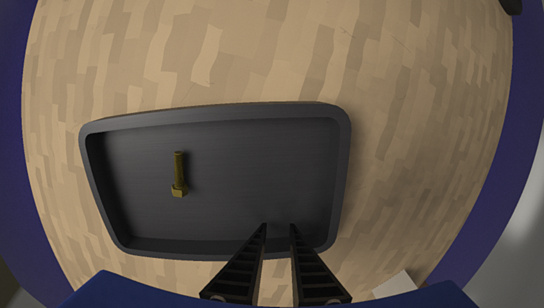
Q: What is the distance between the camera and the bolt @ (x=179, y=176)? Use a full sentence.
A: Along the camera's viewing axis, the bolt @ (x=179, y=176) is 4.3 inches out.
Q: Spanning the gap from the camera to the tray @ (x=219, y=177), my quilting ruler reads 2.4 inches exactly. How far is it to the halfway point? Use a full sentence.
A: That would be 1.2 inches.
